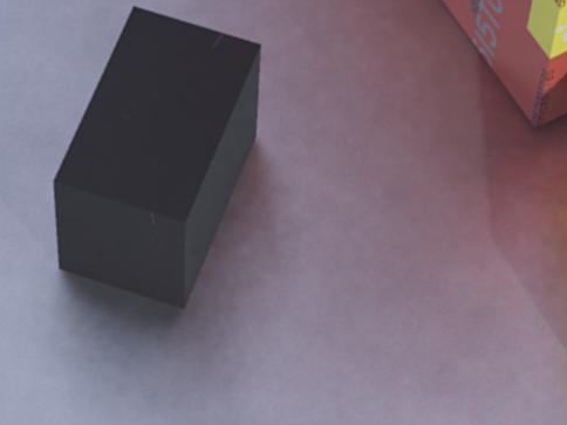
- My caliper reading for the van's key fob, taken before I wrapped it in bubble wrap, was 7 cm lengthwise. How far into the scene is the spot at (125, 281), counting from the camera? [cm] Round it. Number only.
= 78
